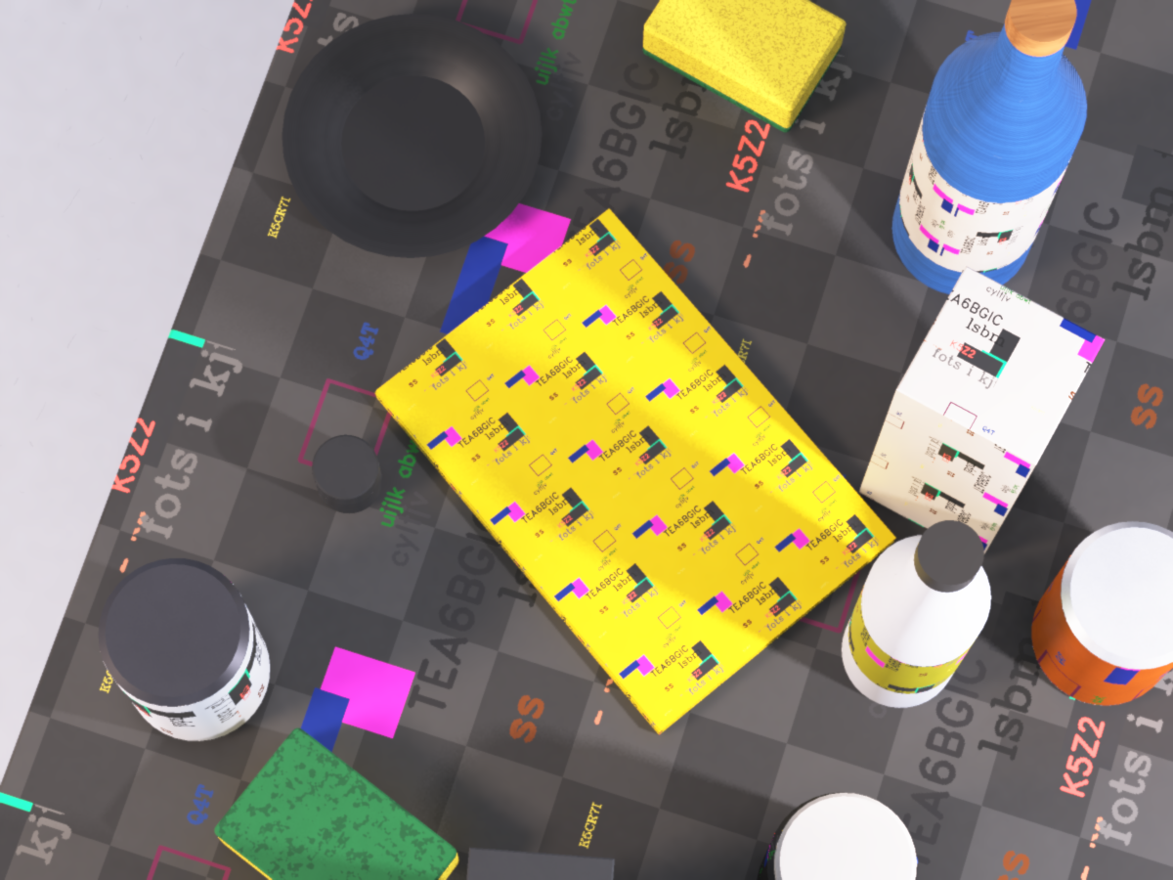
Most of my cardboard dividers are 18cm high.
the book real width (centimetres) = 16
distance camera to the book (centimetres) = 162
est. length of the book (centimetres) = 24
